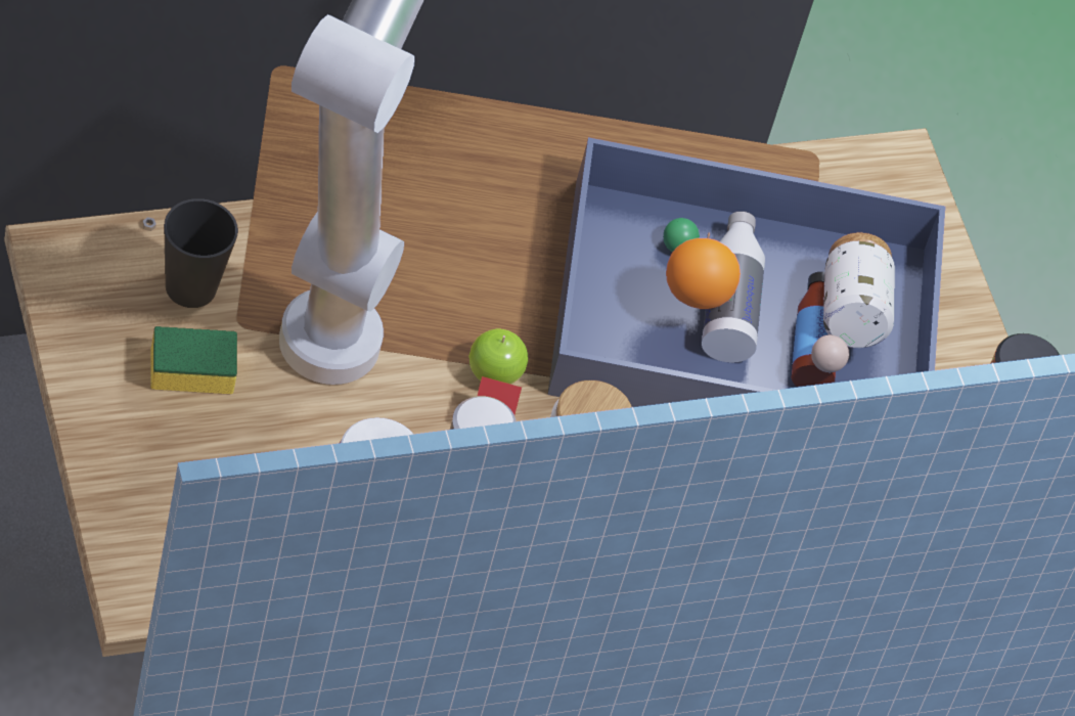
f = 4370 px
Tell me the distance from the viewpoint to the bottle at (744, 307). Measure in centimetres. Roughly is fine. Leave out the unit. 469
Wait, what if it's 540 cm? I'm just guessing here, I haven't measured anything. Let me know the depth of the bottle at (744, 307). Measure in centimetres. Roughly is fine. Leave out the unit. 469
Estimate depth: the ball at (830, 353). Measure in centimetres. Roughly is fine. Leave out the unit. 463
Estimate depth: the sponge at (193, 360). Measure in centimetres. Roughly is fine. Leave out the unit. 456
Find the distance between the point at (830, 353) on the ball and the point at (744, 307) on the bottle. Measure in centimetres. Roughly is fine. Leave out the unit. 11
